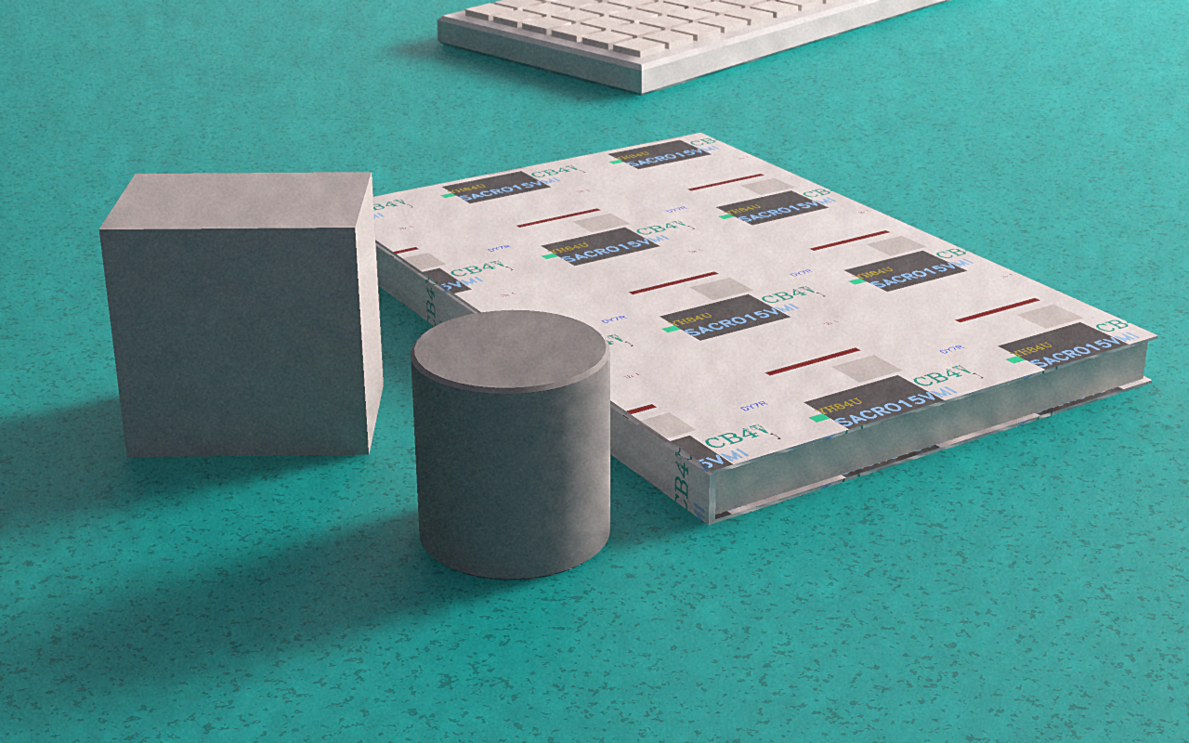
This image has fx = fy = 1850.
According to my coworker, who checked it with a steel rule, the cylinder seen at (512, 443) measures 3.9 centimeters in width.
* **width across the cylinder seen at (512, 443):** 3.9 centimeters
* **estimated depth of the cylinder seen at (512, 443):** 35.9 centimeters
